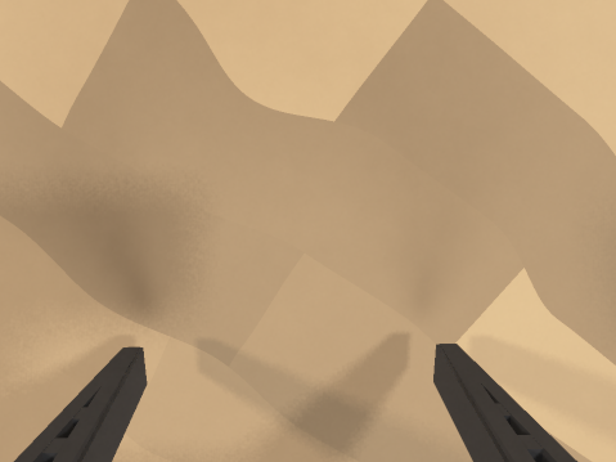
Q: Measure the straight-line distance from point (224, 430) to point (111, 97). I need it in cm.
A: In the real scene, point (224, 430) and point (111, 97) are separated by 10.2 cm, point to point.
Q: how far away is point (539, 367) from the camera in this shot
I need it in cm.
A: Point (539, 367) sits 13.9 cm from the camera.
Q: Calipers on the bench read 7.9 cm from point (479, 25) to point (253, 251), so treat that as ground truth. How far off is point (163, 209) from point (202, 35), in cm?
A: From point (202, 35) to point (163, 209) it is 4.5 cm.
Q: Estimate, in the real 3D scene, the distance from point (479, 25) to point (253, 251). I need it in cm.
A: The distance from point (479, 25) to point (253, 251) is 7.9 cm.
